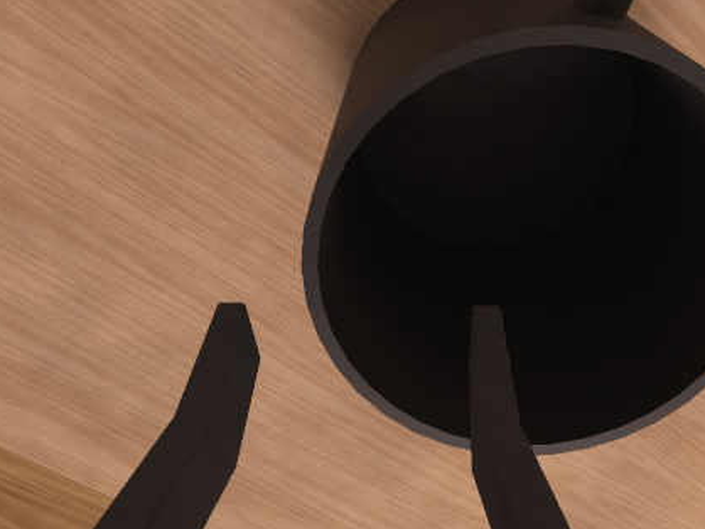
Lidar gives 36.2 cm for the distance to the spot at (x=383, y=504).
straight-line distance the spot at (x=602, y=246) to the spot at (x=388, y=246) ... 7.4 cm
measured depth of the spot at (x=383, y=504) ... 36.2 cm
